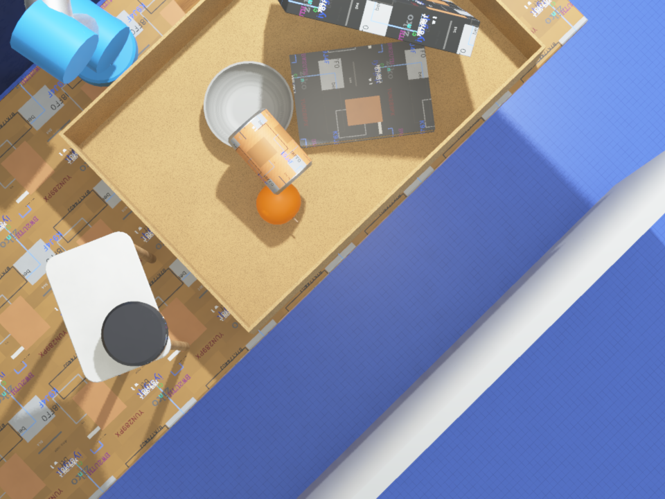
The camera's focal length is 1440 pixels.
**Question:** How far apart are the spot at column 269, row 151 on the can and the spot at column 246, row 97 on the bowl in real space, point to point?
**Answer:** approx. 0.17 m

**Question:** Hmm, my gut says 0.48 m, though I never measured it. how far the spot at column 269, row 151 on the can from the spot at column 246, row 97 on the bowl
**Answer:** approx. 0.17 m

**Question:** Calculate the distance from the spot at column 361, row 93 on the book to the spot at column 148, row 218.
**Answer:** approx. 0.38 m

